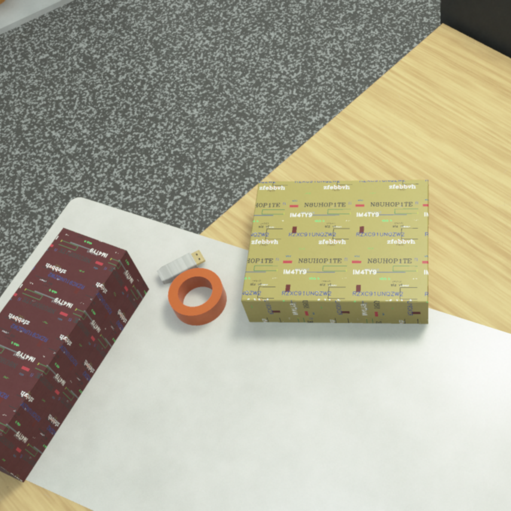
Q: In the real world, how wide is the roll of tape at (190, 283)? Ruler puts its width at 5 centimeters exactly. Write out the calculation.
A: Actual span = 5.0 cm (as stated)
So the width is 5.0 cm.
